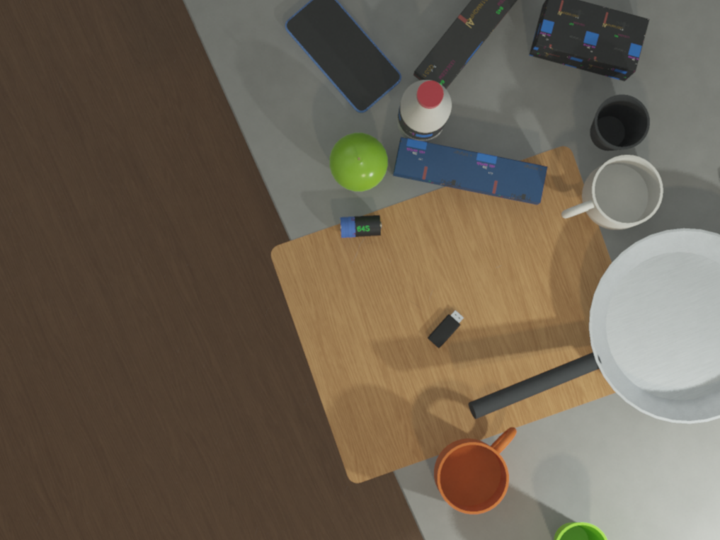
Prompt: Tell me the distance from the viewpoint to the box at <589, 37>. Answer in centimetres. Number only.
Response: 206

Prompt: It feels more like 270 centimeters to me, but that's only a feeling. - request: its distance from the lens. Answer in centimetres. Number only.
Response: 206

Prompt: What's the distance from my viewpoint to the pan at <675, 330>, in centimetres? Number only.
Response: 213

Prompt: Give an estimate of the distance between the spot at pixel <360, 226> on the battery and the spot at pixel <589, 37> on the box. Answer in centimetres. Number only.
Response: 36

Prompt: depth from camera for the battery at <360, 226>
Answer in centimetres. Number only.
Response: 210

